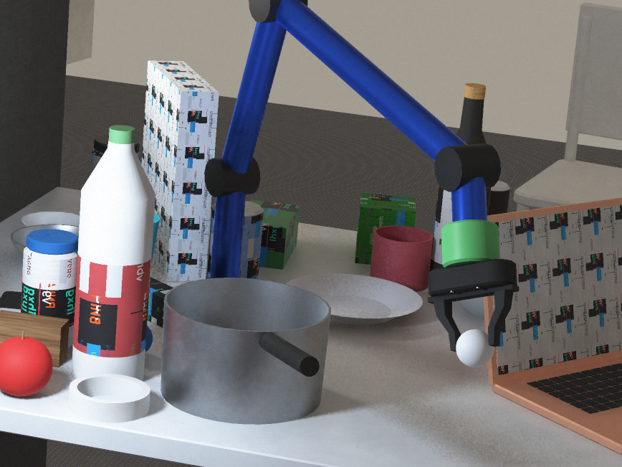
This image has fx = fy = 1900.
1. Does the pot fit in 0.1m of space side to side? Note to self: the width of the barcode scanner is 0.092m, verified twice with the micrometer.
no
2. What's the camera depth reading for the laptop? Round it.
approximately 2.5m
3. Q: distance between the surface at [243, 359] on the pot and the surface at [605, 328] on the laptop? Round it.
approximately 0.6m
